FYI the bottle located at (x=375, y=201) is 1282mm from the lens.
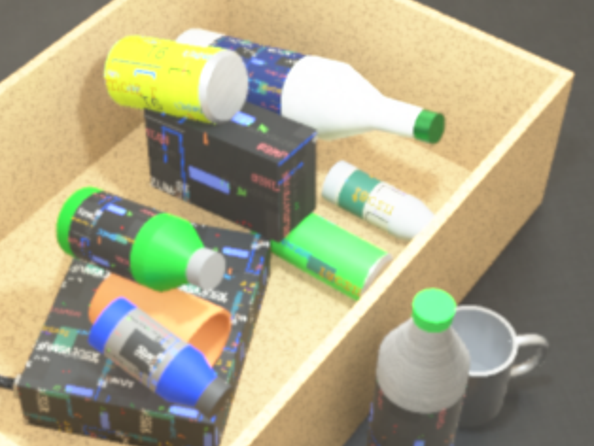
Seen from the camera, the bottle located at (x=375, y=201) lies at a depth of 1282mm.
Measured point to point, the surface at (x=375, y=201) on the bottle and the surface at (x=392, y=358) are 313mm apart.
